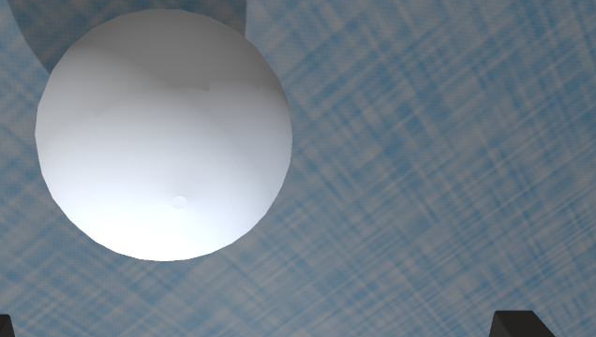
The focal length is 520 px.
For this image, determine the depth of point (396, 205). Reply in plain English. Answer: I'd say 218mm.
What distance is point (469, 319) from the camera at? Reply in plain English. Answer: Depth: 268mm.
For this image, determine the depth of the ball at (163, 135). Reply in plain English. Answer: Looks like 106mm.
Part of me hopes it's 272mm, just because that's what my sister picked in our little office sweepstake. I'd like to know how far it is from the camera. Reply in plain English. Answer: The depth is 106mm.
